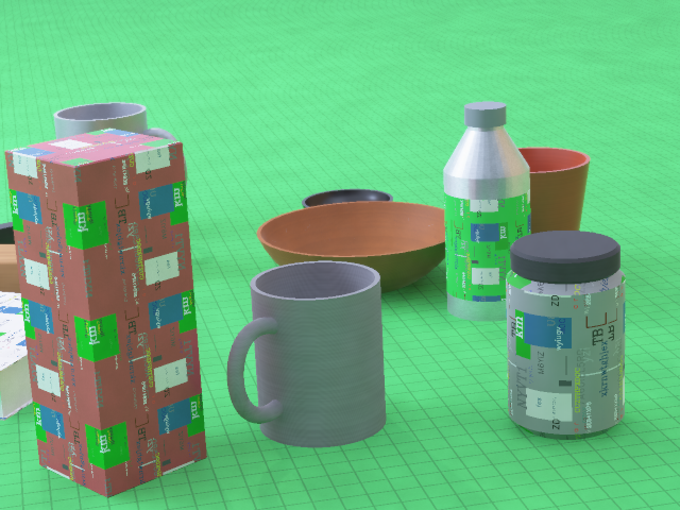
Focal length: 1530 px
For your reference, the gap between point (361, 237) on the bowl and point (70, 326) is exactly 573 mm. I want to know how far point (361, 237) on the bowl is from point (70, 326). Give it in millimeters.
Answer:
573 mm
